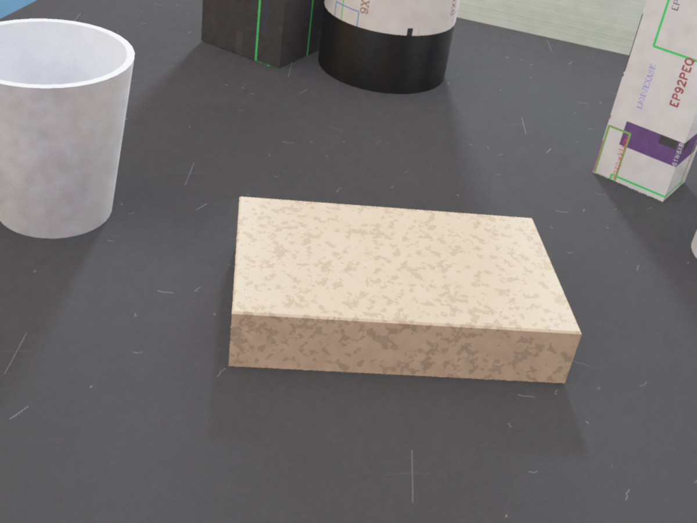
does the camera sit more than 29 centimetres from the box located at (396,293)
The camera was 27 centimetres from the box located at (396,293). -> No
